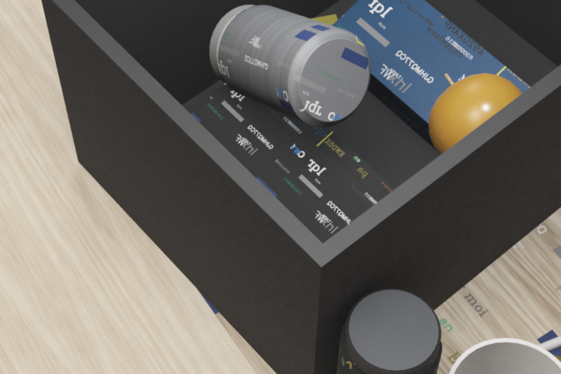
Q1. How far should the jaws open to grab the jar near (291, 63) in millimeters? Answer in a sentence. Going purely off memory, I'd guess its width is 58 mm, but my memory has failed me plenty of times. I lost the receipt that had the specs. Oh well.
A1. It measures about 70 millimetres.

